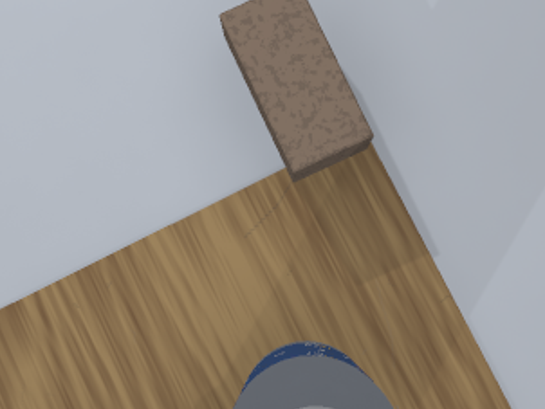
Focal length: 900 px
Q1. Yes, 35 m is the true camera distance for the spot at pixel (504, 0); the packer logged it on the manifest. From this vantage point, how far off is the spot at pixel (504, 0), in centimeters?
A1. Roughly 35.3 cm. The 35 m figure must have the wrong number or unit.

